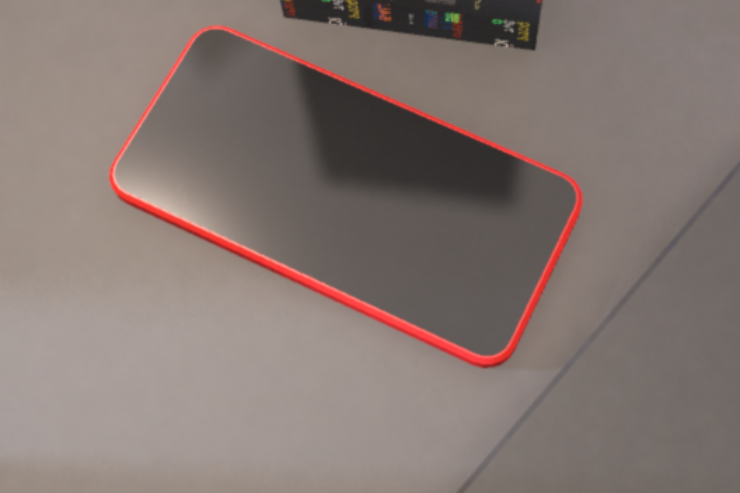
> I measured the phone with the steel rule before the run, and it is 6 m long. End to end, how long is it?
Roughly 6in. The 6 m figure must have the wrong number or unit.
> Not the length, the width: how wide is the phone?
3in
